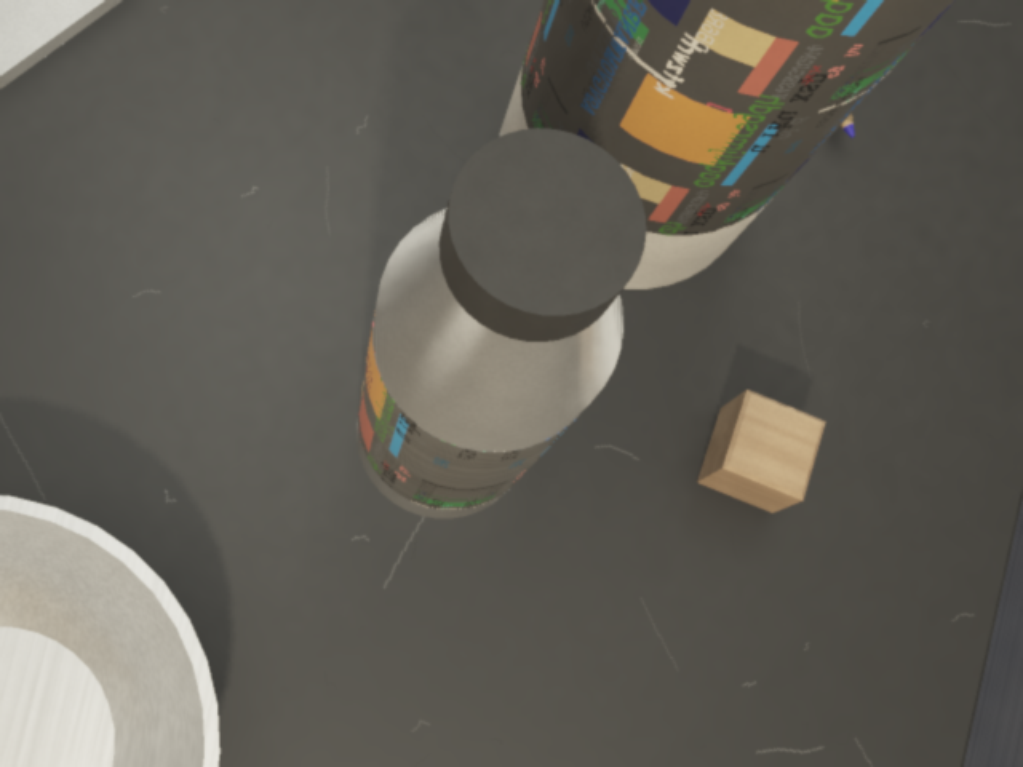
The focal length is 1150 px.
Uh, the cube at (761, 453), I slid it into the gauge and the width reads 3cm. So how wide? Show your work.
Real size ≈ 3.0 cm (given)
So the width is 3.0 cm.
